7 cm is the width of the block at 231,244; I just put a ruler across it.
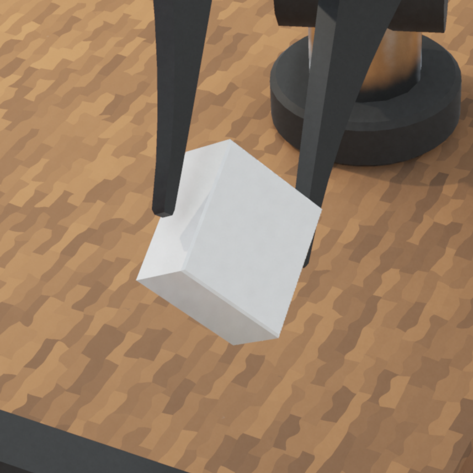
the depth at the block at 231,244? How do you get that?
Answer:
Real span = 7.0 cm (your figure)
Edge pixels: (166, 216), (301, 269)
Span in the image = √((301 - 166)² + (269 - 216)²) = 145 px
Focal length ≈ 1710 px
Distance = focal length · real span / span in the image = 1710 · 7.0 / 145 = 82.6 cm
